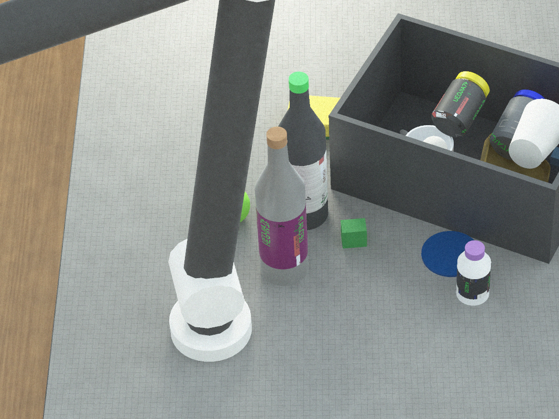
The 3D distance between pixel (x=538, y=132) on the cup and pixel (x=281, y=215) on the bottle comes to 0.42 m.
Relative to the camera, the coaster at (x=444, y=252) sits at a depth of 3.15 m.
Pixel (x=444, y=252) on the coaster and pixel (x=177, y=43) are 0.67 m apart.
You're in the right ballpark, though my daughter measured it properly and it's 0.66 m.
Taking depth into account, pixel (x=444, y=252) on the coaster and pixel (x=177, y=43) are 0.66 m apart.
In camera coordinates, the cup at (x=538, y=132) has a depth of 3.03 m.
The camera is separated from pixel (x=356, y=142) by 3.11 m.
